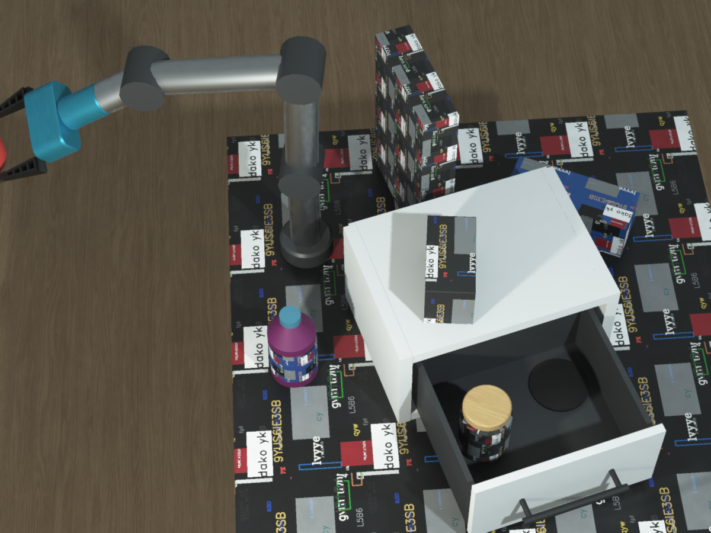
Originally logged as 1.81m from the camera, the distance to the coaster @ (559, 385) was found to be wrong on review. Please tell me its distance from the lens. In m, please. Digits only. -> 2.21
